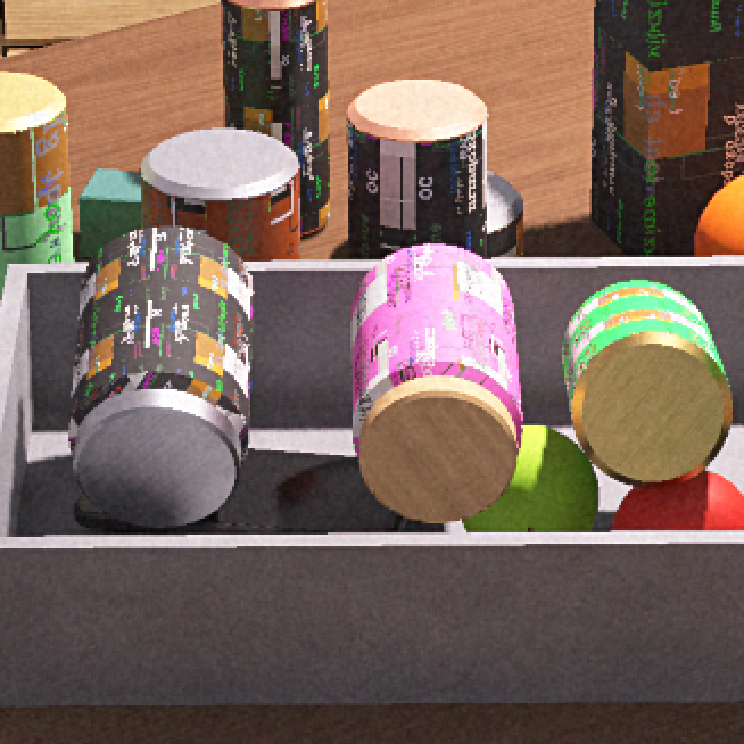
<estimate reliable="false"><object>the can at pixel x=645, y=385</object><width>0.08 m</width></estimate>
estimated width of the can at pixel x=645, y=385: 0.06 m
